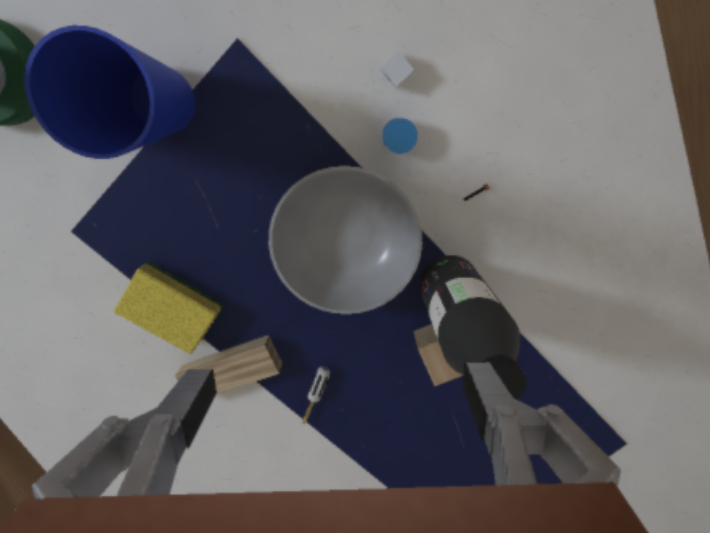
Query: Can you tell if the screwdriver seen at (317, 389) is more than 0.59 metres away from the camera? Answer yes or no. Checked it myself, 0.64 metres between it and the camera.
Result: Yes
